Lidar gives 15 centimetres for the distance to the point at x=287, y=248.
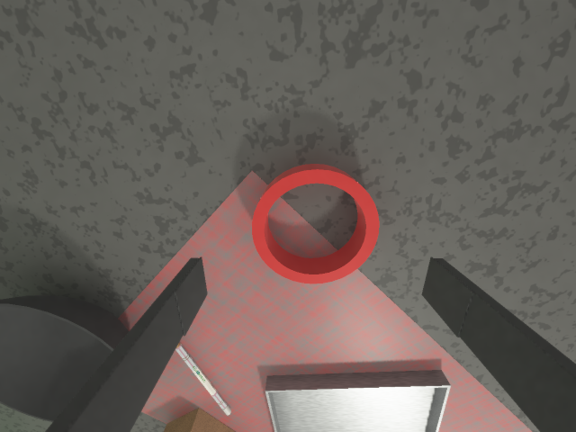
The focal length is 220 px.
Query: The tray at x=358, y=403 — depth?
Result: 21 centimetres
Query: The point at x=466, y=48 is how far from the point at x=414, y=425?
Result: 32 centimetres
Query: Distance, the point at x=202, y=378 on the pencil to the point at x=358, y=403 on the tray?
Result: 15 centimetres
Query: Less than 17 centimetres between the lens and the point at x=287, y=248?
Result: Yes
